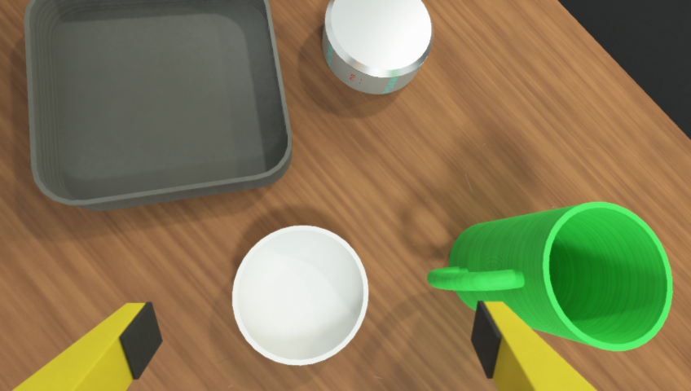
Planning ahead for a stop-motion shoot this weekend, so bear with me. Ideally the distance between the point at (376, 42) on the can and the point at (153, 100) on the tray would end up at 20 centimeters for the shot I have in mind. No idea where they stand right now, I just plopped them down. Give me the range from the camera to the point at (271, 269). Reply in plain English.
The point at (271, 269) is at a depth of 24.1 centimeters.
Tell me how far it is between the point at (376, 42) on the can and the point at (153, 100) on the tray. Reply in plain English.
From the point at (376, 42) on the can to the point at (153, 100) on the tray it is 17 centimeters.
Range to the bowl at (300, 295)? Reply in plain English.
The depth of the bowl at (300, 295) is 24.2 centimeters.
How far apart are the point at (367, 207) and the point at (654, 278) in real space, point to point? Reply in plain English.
Measured in 3D, the distance from the point at (367, 207) to the point at (654, 278) is 17.2 centimeters.
